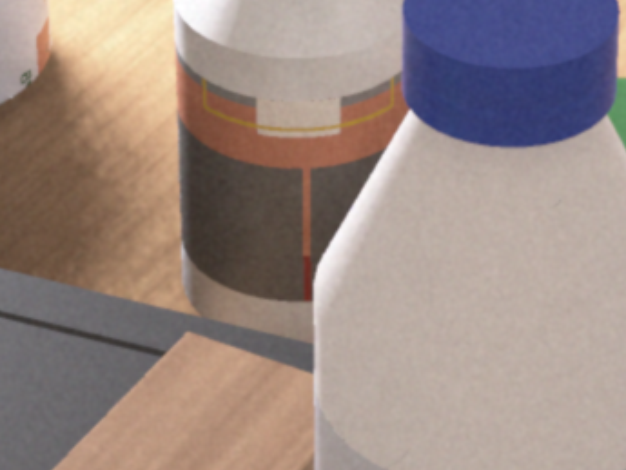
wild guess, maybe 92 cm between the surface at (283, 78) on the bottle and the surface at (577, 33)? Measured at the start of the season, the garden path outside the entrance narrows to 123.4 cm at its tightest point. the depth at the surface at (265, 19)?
106.8 cm
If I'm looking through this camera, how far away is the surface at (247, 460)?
69.4 cm
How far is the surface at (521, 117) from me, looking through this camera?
57.6 cm
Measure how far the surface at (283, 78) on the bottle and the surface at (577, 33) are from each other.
49.4 cm
